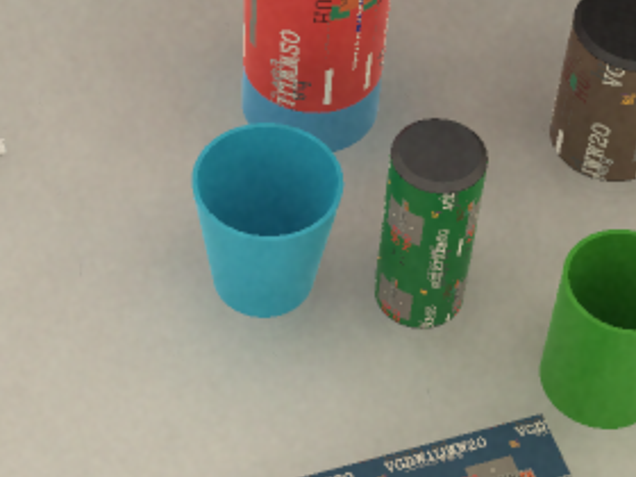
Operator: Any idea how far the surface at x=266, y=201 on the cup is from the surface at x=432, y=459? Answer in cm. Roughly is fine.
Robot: Estimated: 19 centimeters.
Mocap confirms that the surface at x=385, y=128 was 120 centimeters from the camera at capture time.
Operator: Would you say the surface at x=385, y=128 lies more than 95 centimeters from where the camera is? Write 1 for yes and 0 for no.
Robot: 1
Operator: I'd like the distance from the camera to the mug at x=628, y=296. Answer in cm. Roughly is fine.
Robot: 108 centimeters.
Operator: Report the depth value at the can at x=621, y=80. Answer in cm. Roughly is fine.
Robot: 111 centimeters from the camera.
